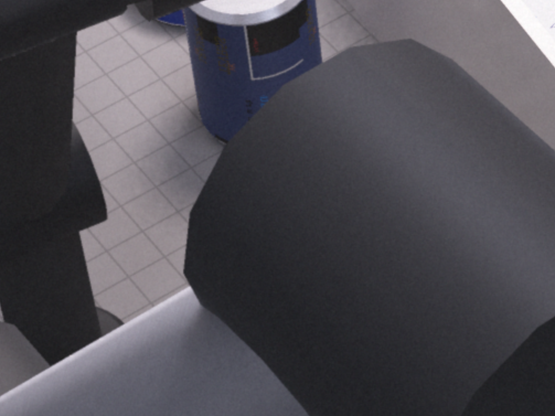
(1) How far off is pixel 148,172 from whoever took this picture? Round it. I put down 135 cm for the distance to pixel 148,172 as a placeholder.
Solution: 159 cm
